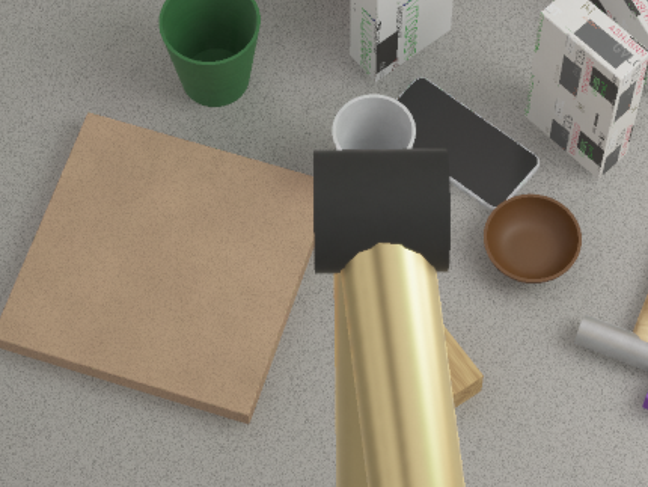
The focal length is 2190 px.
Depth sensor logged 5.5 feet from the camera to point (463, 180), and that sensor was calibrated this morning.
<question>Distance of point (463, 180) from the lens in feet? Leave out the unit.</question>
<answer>5.5</answer>
